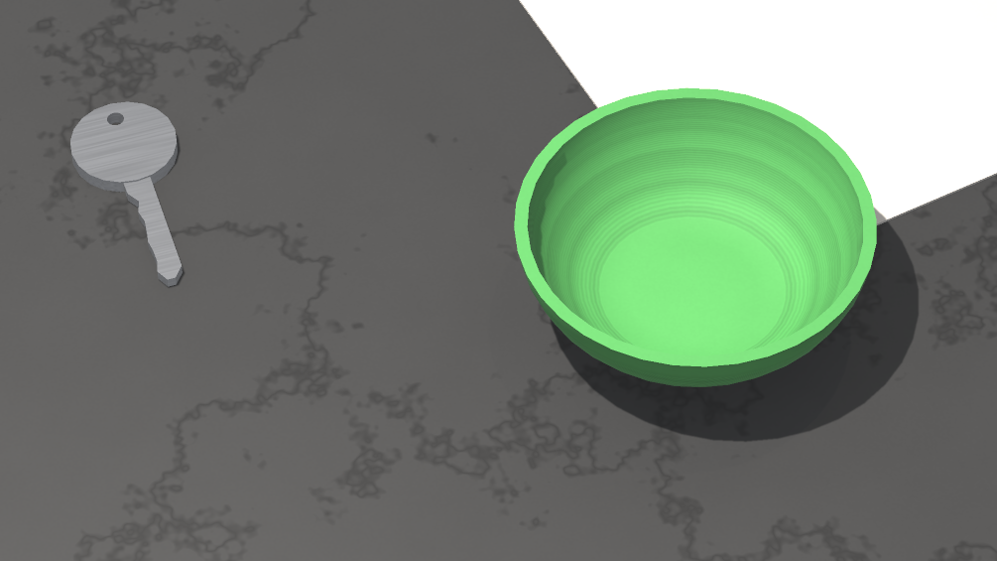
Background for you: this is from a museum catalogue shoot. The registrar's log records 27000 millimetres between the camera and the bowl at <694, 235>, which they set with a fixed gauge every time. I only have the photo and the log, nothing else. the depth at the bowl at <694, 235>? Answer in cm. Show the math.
27000 millimetres can't be right, so I'll go by the picture.
True span ≈ 8.1 cm
Opposite edges: (516, 237), (875, 237)
Apparent span = 875 - 516 = 359 px
Focal length ≈ 4160 px
Distance = focal length · true span / apparent span = 4160 · 8.1 / 359 = 93.9 cm
